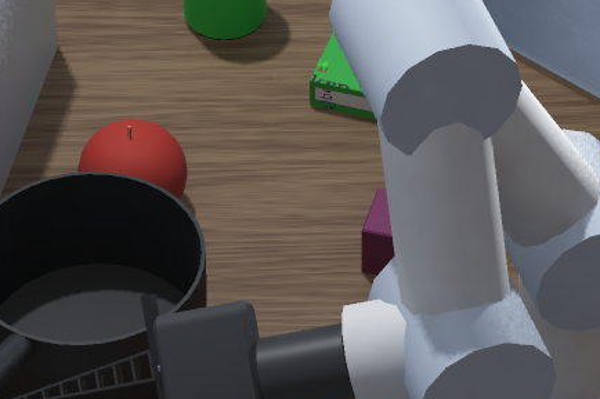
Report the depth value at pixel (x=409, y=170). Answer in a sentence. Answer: Pixel (x=409, y=170) sits about 6.9 ft away.
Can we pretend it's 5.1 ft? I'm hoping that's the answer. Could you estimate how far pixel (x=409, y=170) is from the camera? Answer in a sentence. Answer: Pixel (x=409, y=170) sits about 6.9 ft away.
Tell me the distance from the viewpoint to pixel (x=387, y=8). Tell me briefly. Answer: Depth: 6.8 ft.
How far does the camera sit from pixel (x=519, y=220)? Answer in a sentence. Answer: It's 7.2 ft away.
